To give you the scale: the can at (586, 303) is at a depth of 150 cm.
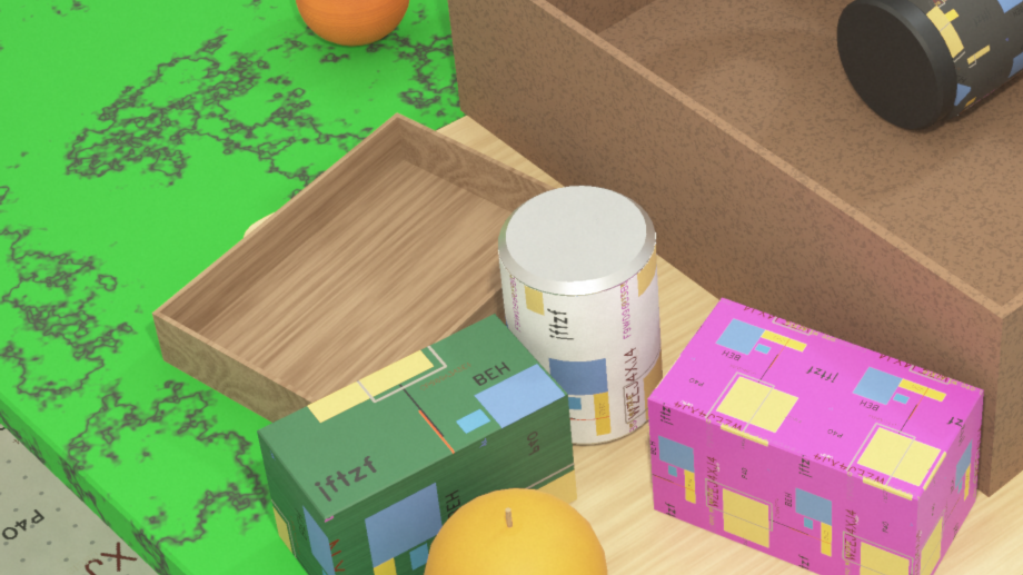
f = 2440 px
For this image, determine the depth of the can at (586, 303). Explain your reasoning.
Distance from the camera ≈ 150.0 cm (your figure)
There's nothing to calculate: the depth is 150.0 cm.
